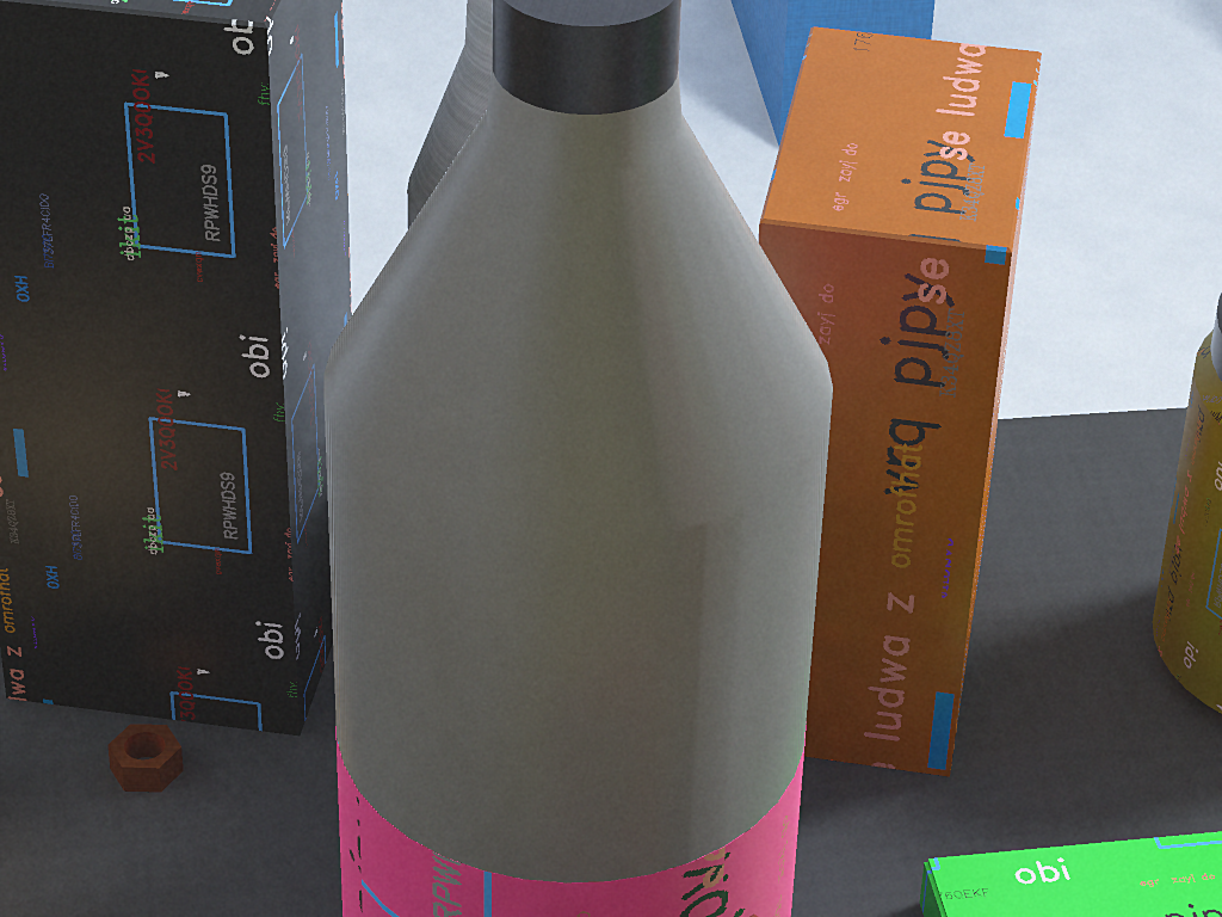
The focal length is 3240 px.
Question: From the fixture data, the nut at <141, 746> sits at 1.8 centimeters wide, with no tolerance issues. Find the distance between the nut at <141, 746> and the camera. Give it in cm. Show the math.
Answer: Physical size ~ 1.8 cm (your figure)
Opposite edges: (109, 758), (181, 758)
Apparent size = 181 - 109 = 72 px
Distance = focal length * physical size / apparent size = 3240 * 1.8 / 72 = 81.0 cm
